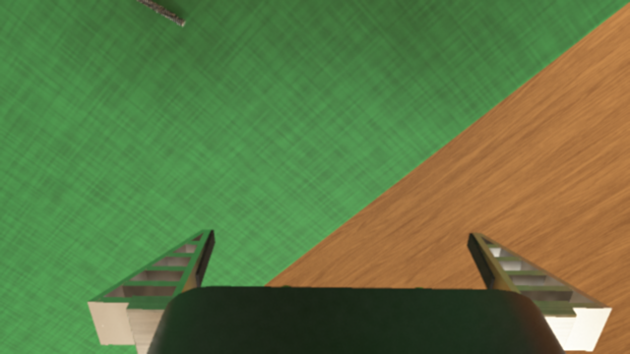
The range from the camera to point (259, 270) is 230 millimeters.
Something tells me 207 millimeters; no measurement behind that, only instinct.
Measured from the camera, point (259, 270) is 230 millimeters away.
